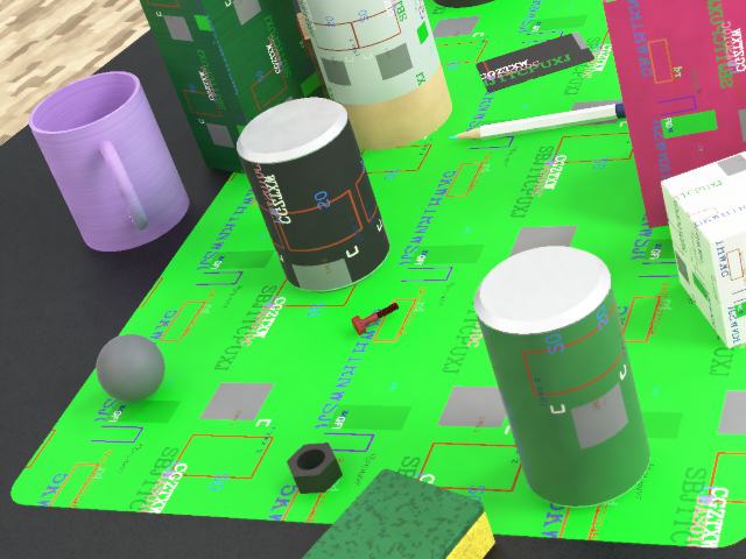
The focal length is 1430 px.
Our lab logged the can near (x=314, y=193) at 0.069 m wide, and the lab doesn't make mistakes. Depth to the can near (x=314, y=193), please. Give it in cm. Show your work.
True size = 6.9 cm, as given
Opposite edges: (262, 213), (368, 177)
Size in the image = √((368 - 262)² + (213 - 177)²) = 112 px
Distance from the camera = focal length × true size / size in the image = 1430 × 6.9 / 112 = 88.1 cm
